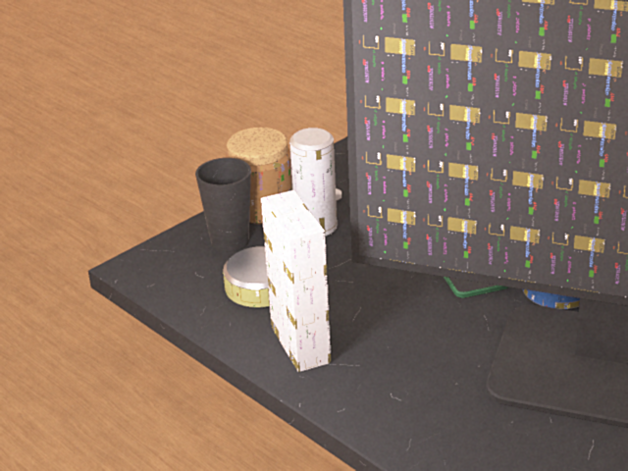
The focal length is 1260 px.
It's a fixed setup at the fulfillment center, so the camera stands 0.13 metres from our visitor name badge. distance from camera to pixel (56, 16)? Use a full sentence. The distance between the lens and pixel (56, 16) is 4.076 metres.
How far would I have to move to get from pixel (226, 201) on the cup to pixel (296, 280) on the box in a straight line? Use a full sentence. As the crow flies, pixel (226, 201) on the cup to pixel (296, 280) on the box is 0.248 metres.
